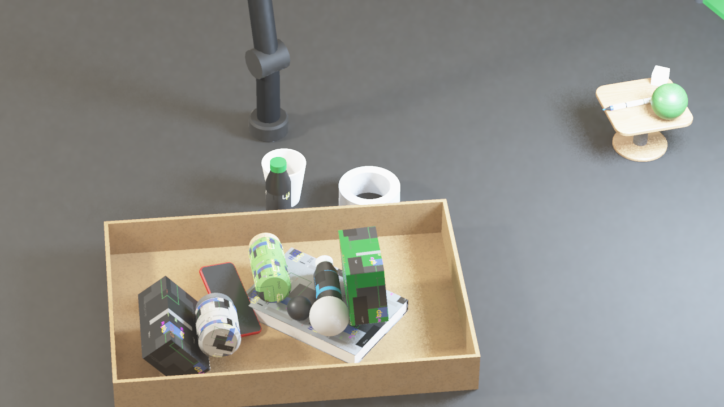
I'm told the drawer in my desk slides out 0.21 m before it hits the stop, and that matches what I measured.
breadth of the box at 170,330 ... 0.09 m
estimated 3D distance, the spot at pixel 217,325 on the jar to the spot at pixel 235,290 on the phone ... 0.18 m
